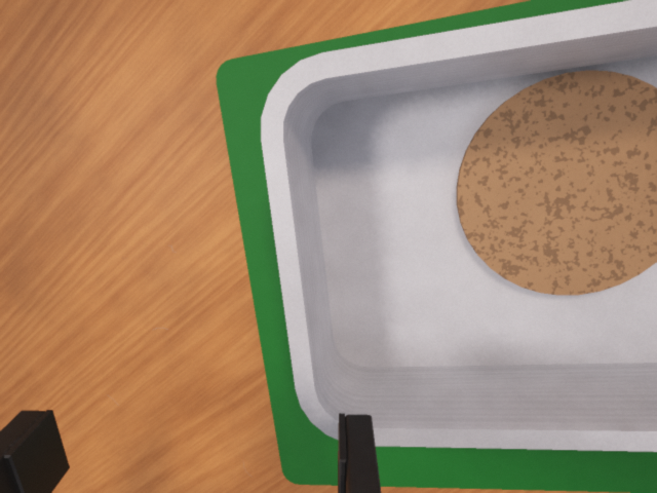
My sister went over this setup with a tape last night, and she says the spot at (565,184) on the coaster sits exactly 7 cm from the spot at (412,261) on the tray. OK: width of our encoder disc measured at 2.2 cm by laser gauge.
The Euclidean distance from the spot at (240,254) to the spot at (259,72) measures 9 cm.
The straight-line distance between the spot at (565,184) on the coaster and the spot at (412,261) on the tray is 7 cm.
